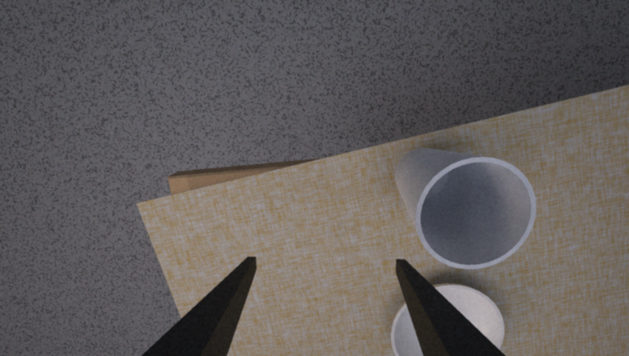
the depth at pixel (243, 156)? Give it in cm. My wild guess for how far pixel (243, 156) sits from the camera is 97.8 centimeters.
Looks like 114.9 centimeters.
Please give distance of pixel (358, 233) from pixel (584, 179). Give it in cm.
Around 21.3 centimeters, point to point.
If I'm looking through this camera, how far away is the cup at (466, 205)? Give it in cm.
Maybe 26.3 centimeters.
